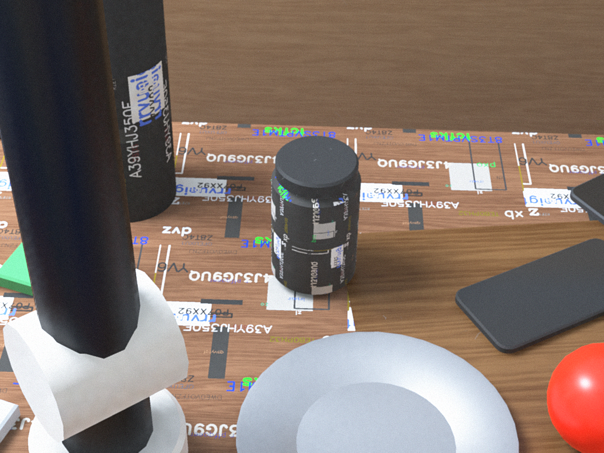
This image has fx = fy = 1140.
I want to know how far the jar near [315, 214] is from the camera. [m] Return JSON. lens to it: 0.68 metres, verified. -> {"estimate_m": 0.68}
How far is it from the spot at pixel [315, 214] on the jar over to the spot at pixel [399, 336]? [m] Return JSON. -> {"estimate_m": 0.09}
